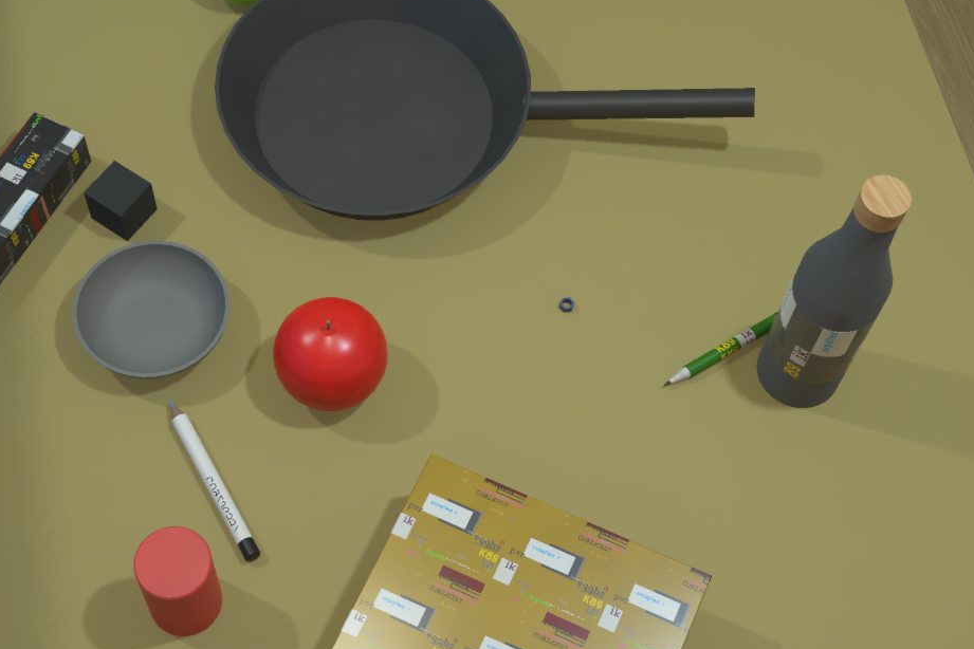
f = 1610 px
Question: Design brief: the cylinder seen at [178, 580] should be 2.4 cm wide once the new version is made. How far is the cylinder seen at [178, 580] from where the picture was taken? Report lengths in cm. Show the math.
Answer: Real span: about 4.7 cm
Endpoints: (143, 595), (213, 567)
Span in the image = sqrt((213 - 143)^2 + (595 - 567)^2) = 75 px
Depth = focal length * real span / span in the image = 1610 * 4.7 / 75 = 100.9 cm
